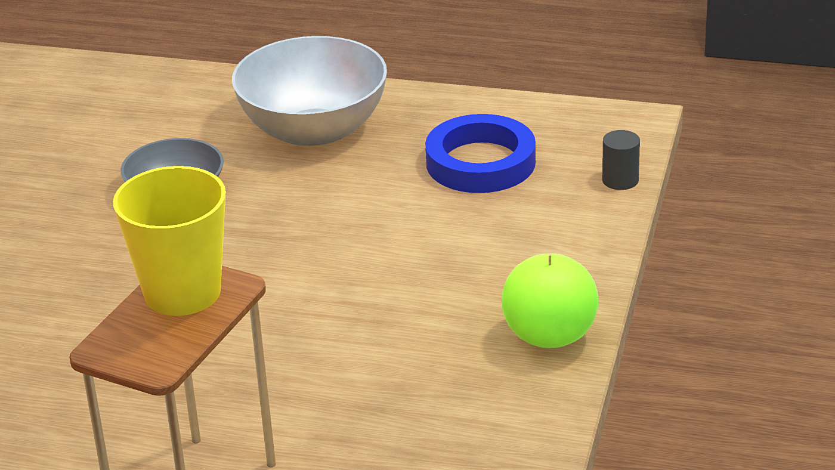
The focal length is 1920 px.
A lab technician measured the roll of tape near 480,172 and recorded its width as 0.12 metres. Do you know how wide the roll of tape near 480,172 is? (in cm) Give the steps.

Physical span = 12.0 cm (as stated)
So the width is 12.0 cm.
